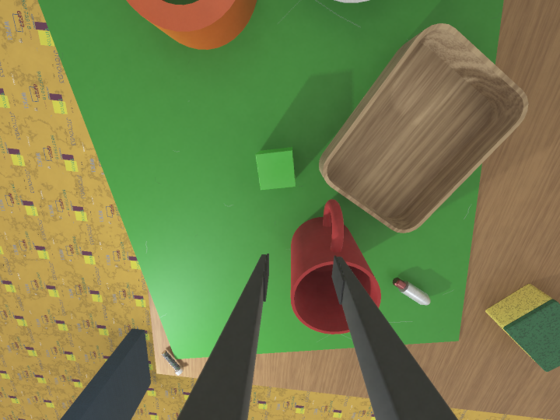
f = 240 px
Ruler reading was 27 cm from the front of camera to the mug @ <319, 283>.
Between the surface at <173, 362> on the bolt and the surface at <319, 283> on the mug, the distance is 26.1 cm.
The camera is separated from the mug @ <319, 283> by 27 cm.
